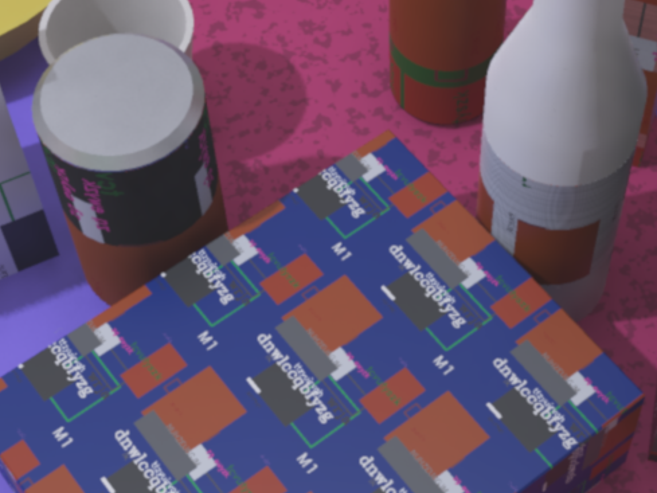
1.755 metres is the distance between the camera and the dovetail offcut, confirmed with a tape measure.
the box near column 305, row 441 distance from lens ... 0.581 metres
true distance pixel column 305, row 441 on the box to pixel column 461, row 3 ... 0.2 metres
